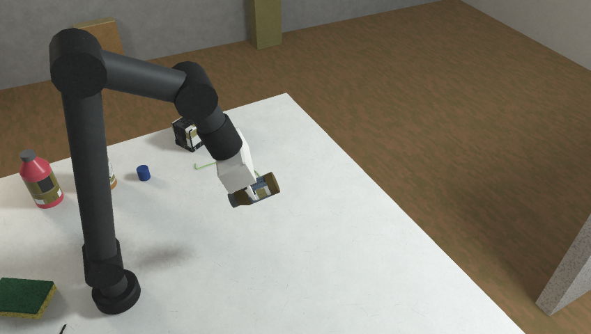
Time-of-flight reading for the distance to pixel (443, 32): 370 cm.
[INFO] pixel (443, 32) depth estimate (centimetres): 370
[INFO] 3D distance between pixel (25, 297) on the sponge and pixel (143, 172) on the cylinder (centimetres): 38
